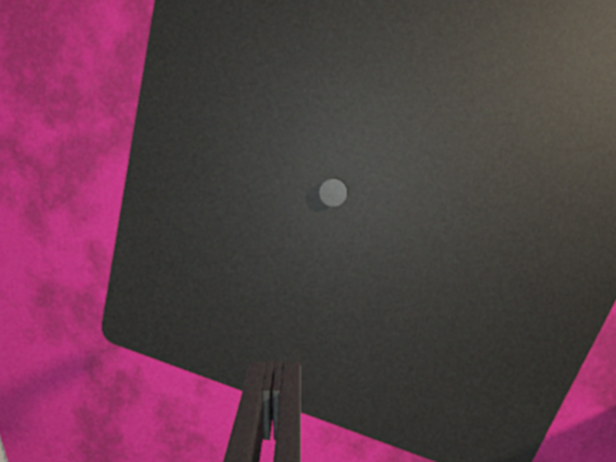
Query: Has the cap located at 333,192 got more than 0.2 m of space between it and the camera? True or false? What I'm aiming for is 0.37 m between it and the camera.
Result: True
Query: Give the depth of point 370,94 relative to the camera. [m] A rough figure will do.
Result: About 0.31 m
